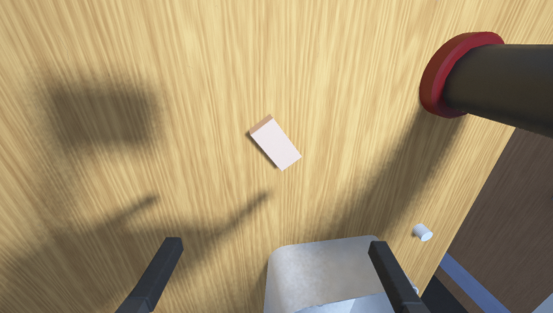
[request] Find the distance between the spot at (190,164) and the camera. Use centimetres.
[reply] 22.8 cm, roughly.
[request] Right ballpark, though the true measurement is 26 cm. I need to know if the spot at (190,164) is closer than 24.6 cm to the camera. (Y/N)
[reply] N
